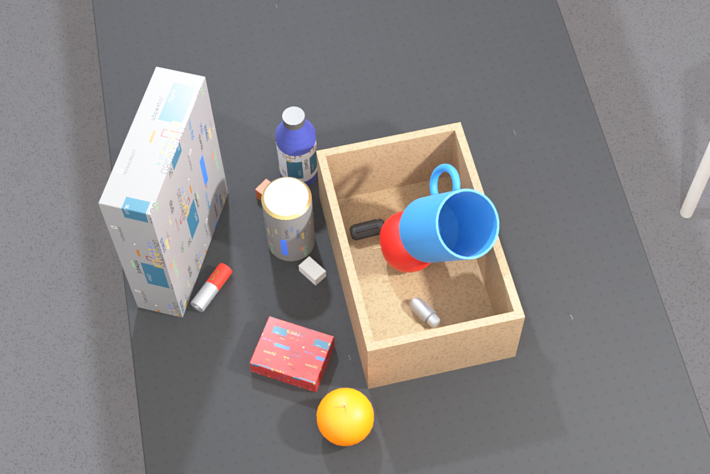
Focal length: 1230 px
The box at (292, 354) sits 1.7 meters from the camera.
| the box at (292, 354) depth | 1.7 meters |
